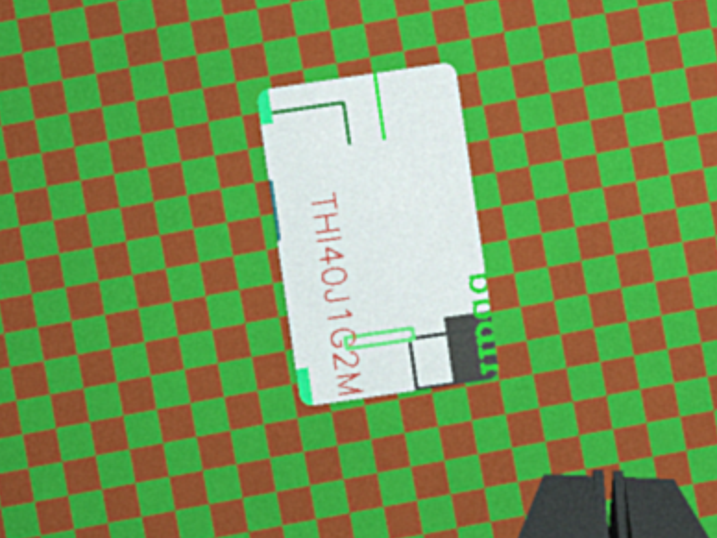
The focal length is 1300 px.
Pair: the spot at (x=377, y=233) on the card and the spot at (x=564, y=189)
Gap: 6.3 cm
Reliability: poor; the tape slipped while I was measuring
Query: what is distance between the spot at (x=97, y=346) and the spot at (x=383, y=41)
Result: About 11.3 cm, straight-line.
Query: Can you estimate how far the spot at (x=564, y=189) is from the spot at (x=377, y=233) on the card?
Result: approx 5.2 cm
